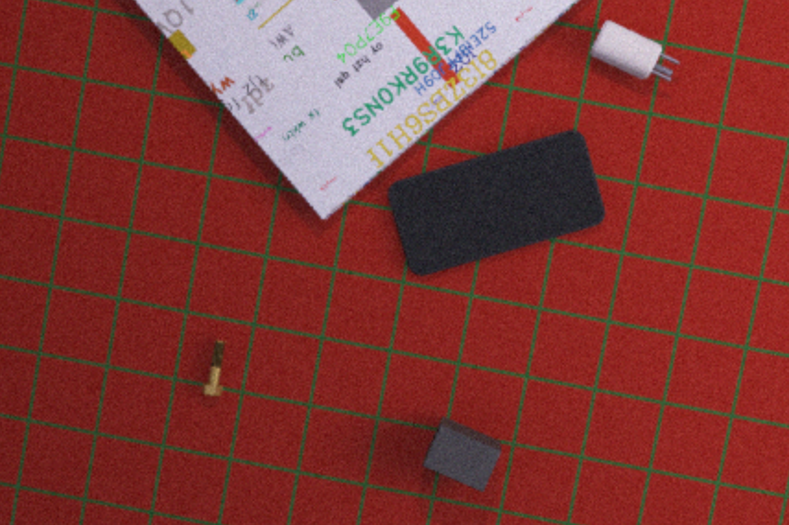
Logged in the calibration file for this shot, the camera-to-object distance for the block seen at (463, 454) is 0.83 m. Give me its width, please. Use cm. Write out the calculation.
Depth ≈ 83.0 cm (from the question)
Endpoints: (431, 440), (492, 467)
Size in the image = √((492 − 431)² + (467 − 440)²) = 67 px
Focal length ≈ 1190 px
Actual size = depth × size in the image / focal length = 83.0 × 67 / 1190 = 4.7 cm
